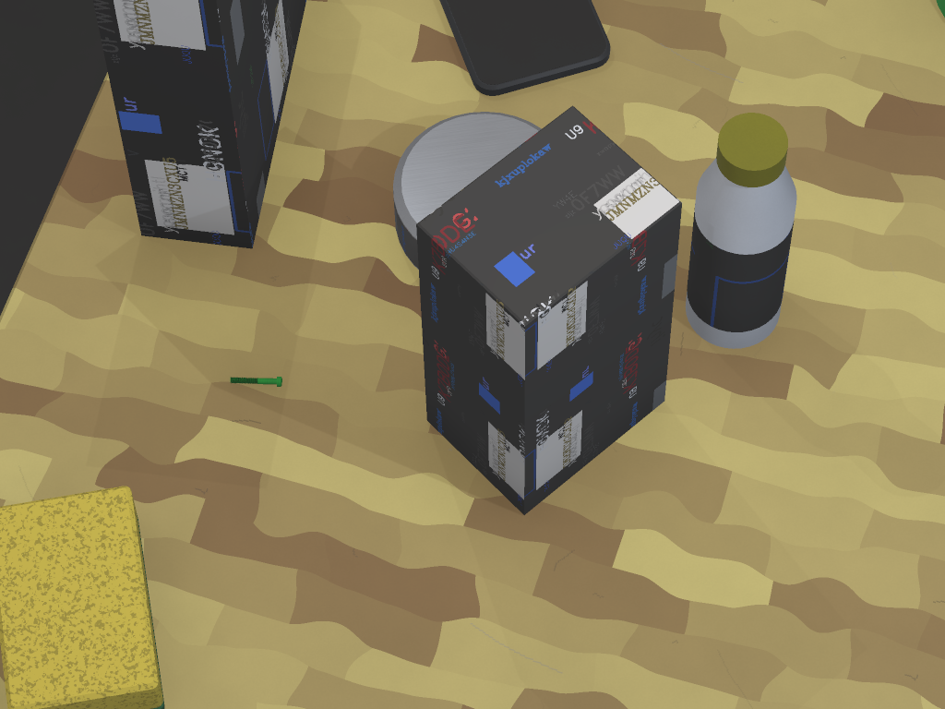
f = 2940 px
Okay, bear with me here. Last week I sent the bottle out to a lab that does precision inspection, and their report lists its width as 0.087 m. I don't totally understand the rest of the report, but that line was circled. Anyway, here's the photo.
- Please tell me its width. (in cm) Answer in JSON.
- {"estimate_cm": 8.7}
